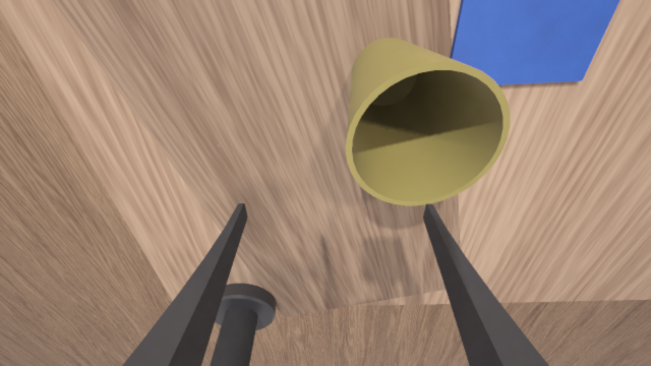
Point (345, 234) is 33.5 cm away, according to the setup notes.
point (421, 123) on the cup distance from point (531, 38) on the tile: 10.1 cm
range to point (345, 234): 33.5 cm
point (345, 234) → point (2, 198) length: 140.7 cm
